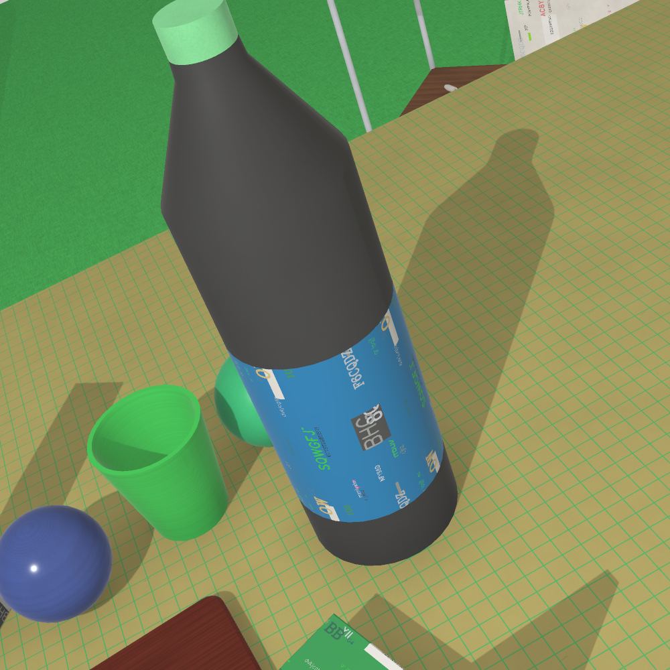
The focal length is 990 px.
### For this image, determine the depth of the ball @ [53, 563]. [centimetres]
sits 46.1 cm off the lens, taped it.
46.1 cm

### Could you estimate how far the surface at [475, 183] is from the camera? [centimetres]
68 cm

